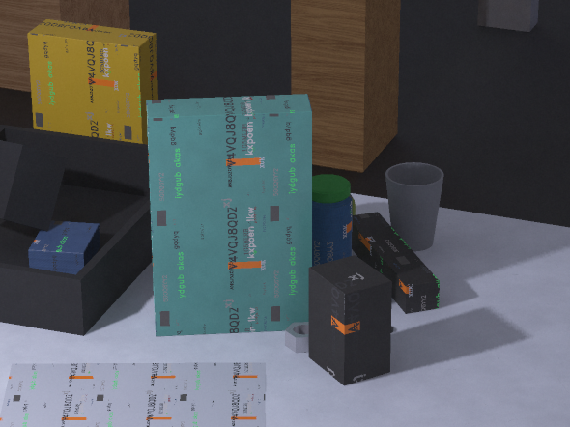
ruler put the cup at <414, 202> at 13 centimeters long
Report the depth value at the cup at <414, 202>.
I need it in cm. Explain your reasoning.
Physical span = 13.0 cm (your figure)
Edges: (404, 241), (416, 163)
Apparent span = √((416 − 404)² + (241 − 163)²) = 79 px
Focal length ≈ 2150 px
Depth = focal length × physical span / apparent span = 2150 × 13.0 / 79 = 353.8 cm
